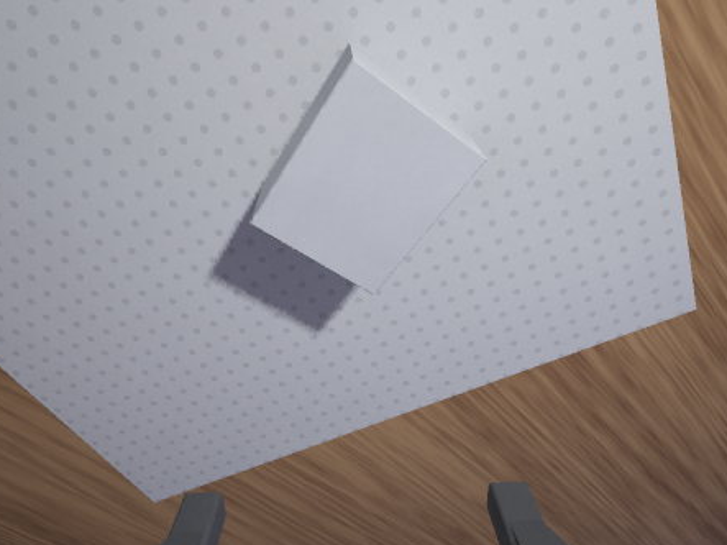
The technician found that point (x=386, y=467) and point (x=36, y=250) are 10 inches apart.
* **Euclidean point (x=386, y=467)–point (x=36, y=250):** 10 inches
